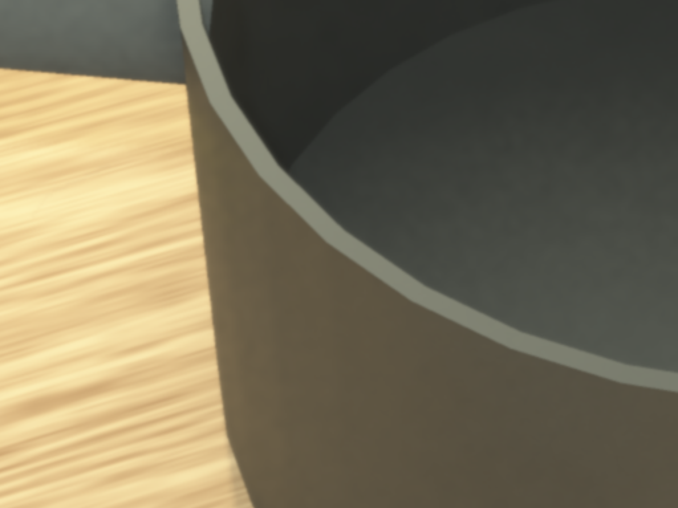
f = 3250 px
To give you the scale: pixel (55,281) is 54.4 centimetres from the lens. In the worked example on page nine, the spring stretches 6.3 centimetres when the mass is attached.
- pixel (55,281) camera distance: 54.4 centimetres
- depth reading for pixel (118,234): 55.1 centimetres
